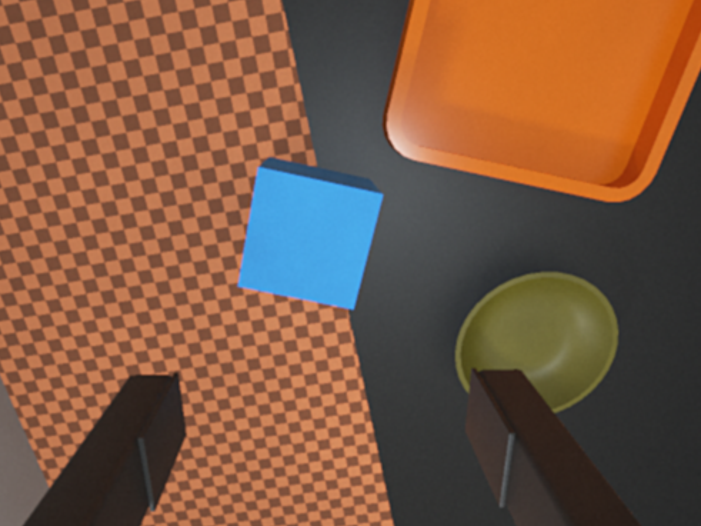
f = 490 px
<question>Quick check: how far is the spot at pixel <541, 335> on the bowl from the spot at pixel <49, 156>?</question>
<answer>About 301 mm.</answer>
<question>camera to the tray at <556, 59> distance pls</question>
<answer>About 262 mm.</answer>
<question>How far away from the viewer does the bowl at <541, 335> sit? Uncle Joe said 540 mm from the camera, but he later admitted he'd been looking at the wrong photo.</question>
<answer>About 305 mm.</answer>
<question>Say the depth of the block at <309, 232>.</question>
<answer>About 223 mm.</answer>
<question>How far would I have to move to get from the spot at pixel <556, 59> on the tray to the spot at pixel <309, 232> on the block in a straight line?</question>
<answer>About 156 mm.</answer>
